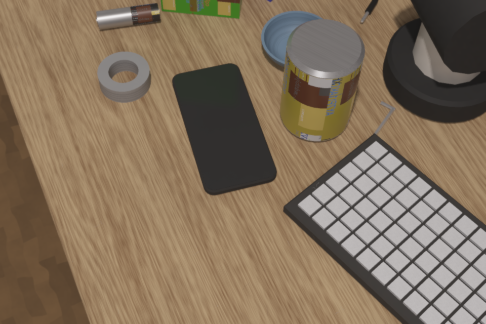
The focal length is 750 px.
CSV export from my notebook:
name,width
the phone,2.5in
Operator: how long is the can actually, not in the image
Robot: 4.2in
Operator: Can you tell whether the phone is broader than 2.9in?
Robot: no
